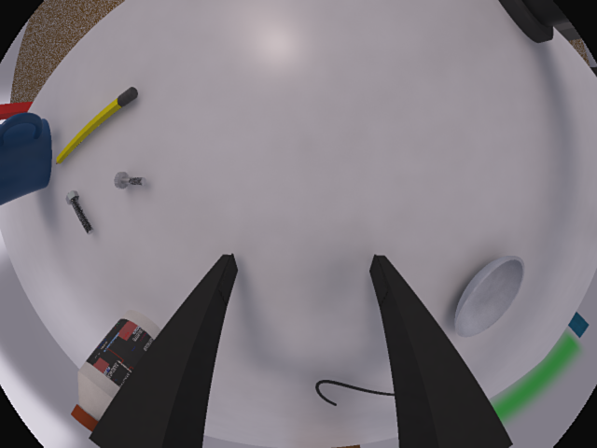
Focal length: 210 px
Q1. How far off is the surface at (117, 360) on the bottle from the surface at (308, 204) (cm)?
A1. It's about 20.2 cm.

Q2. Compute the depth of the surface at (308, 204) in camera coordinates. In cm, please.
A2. Roughly 11.4 cm from the viewpoint.

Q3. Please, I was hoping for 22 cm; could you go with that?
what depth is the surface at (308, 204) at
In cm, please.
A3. About 11.4 cm from the camera.

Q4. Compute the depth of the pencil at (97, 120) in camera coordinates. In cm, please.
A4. Approximately 8.8 cm.

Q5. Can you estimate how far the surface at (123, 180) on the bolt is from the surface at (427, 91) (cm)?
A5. Roughly 19.5 cm.

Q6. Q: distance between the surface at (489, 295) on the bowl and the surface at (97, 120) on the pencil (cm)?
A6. It comes to 35.3 cm.

